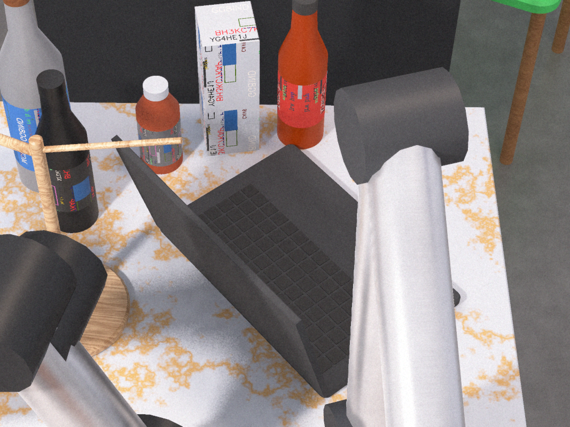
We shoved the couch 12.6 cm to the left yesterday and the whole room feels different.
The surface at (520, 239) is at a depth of 264.2 cm.
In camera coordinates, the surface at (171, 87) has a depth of 214 cm.
